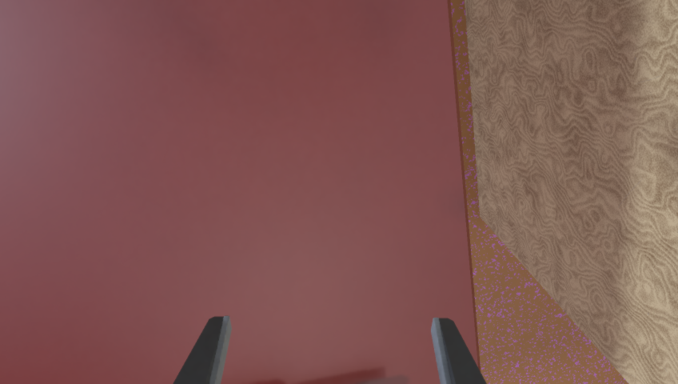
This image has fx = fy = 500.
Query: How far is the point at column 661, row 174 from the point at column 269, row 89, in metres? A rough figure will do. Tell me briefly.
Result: It comes to 0.39 m.
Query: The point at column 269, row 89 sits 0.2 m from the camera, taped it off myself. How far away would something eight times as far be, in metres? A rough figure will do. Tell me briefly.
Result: That comes to 1.6 m.
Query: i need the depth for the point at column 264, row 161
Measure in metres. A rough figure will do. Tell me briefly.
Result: 0.21 m from the camera.
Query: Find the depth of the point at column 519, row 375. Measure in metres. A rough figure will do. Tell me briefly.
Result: The depth is 1.11 m.
